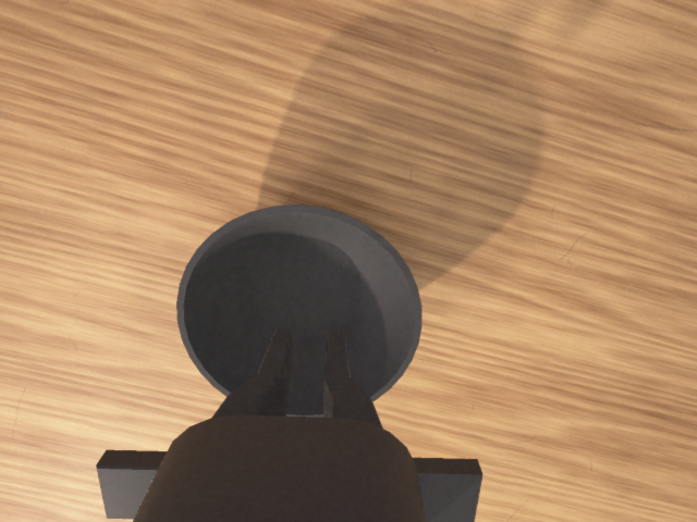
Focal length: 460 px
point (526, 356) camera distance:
24.6 centimetres
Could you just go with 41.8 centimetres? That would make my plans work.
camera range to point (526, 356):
24.6 centimetres
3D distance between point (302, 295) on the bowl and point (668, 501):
26.3 centimetres
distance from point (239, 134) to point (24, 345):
16.5 centimetres
